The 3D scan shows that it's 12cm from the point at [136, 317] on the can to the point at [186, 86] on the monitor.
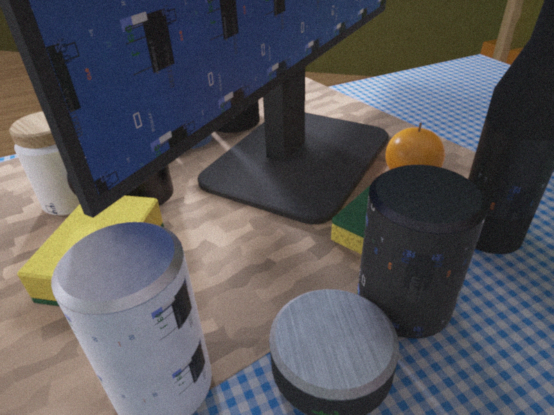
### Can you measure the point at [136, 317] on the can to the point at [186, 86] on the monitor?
12cm.

